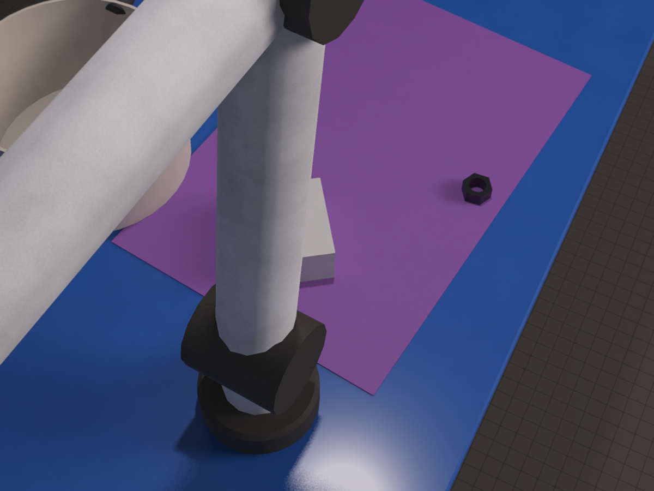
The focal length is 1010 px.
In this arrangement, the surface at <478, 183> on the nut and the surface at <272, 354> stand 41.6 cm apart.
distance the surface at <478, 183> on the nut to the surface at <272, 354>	41.6 cm
